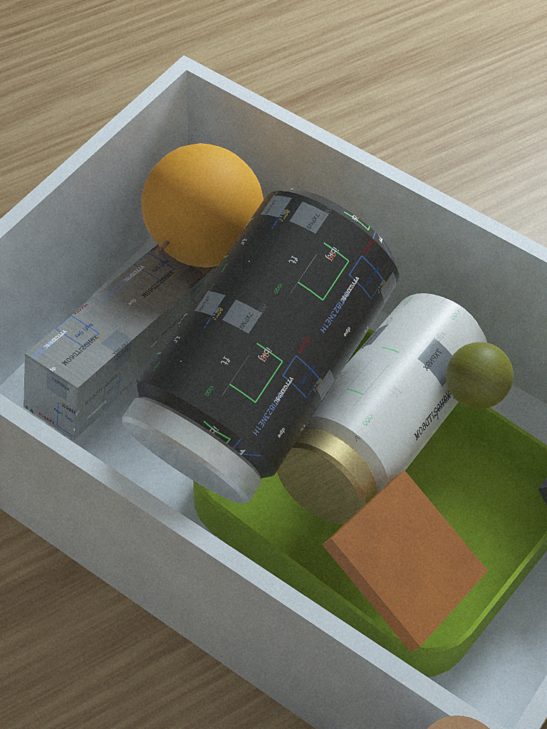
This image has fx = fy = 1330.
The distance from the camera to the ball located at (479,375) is 68.7 cm.
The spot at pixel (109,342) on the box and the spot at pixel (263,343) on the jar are 12.5 cm apart.
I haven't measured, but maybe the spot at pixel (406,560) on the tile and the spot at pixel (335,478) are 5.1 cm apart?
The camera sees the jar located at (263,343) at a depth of 63.2 cm.
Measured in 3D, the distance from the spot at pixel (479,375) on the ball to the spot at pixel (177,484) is 19.4 cm.
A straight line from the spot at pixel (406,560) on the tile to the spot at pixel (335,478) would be 5.5 cm long.
